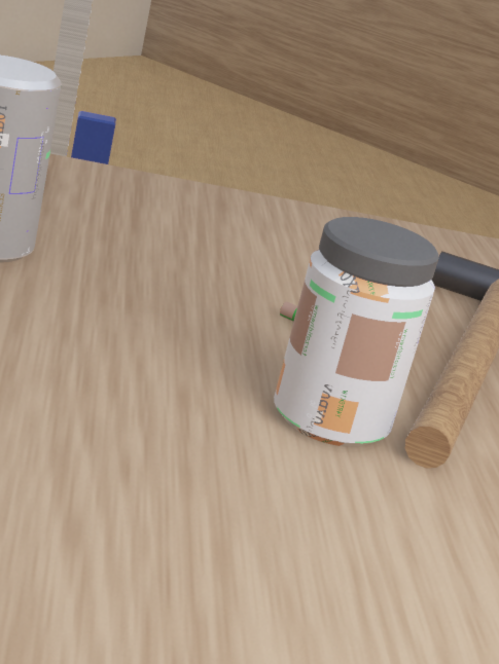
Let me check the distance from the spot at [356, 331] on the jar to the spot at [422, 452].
8.2cm.
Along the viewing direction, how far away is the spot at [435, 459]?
67.4cm.
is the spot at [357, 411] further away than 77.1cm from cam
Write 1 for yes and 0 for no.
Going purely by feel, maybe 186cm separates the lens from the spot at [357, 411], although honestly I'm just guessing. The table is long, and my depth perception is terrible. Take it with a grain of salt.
0.
